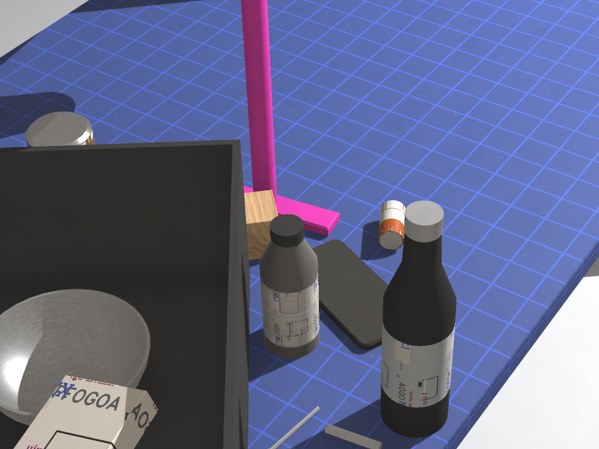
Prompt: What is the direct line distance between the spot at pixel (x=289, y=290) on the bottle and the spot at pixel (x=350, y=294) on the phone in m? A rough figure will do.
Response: 0.12 m.

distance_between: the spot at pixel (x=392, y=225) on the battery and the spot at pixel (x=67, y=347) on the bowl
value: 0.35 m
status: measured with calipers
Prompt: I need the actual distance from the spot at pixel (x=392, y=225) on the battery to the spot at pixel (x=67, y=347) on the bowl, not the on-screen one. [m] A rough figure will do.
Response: 0.35 m.

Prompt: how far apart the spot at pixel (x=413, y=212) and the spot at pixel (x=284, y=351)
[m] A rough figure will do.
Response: 0.26 m.

